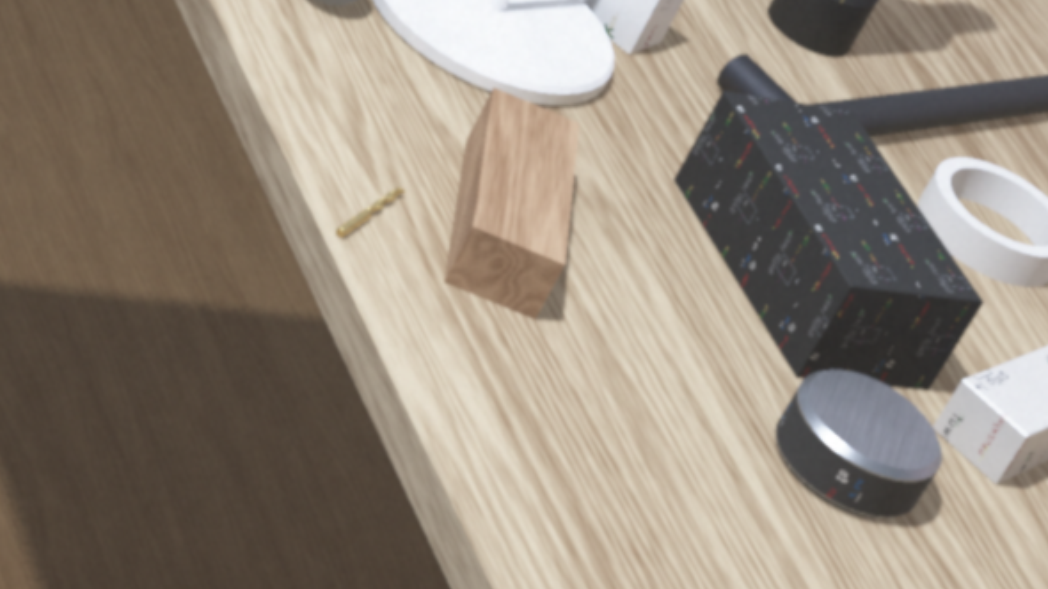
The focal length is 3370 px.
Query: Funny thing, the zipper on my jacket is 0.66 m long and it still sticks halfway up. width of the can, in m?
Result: Around 0.08 m, I'd say.
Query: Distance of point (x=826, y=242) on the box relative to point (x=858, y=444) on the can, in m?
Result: About 0.14 m.
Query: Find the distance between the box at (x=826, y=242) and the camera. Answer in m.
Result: The camera is 1.82 m from the box at (x=826, y=242).
